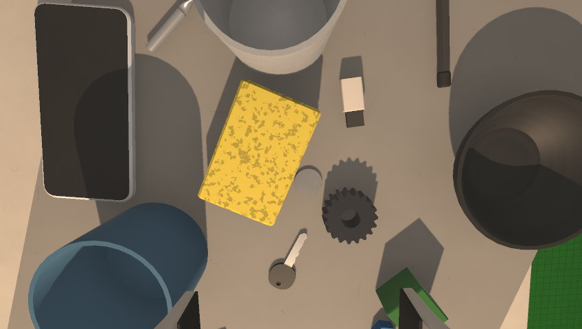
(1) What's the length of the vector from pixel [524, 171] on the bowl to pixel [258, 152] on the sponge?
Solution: roughly 0.216m
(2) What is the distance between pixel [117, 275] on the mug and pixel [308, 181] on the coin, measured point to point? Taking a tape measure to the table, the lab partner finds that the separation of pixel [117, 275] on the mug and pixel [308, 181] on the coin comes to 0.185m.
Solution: 0.185m
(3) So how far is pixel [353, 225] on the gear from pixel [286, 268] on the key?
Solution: roughly 0.07m
